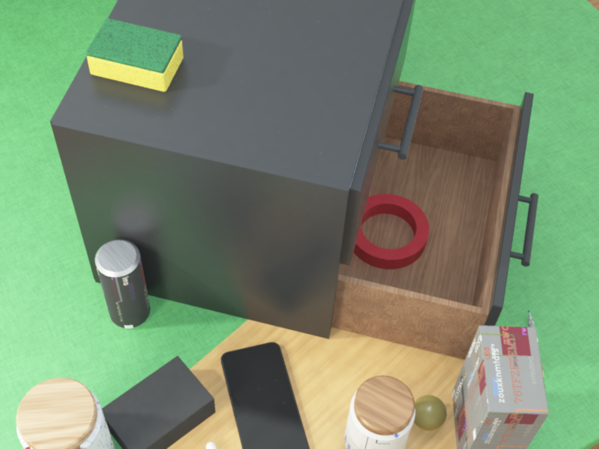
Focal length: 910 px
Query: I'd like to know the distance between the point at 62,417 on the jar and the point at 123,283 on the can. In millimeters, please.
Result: 189
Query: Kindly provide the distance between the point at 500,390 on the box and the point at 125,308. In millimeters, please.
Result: 466
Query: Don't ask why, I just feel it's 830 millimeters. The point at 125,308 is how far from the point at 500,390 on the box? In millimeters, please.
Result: 466
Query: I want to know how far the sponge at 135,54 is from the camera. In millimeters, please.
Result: 972
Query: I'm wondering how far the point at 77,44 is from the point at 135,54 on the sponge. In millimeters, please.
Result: 542
